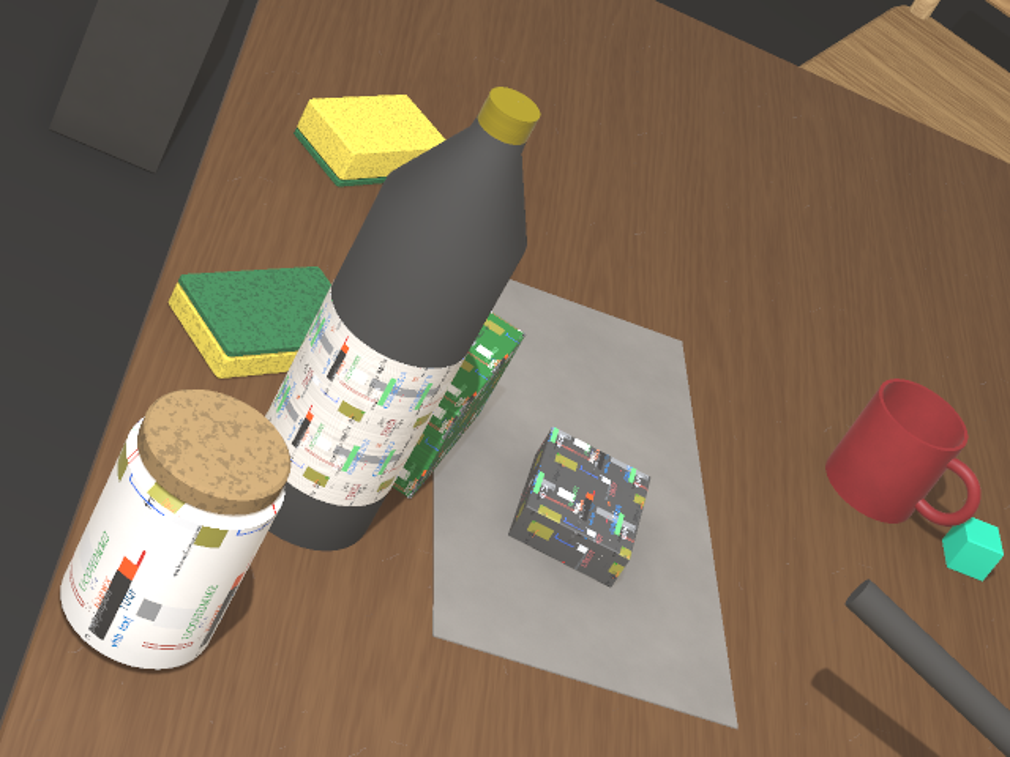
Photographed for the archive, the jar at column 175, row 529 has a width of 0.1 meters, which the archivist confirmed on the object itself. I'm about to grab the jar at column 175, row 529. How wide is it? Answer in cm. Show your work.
Physical size = 10.0 cm (your figure)
There's nothing to calculate: the width is 10.0 cm.
